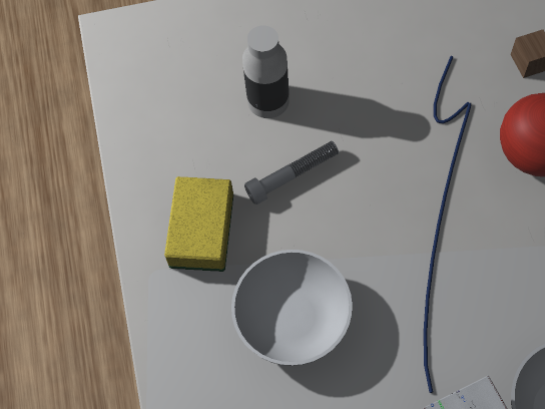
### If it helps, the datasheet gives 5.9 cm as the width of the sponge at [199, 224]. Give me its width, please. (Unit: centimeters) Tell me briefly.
5.9 cm

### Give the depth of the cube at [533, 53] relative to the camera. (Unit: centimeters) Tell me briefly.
Depth: 100.7 cm.

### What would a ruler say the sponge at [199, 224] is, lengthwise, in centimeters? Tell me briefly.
8.8 cm.

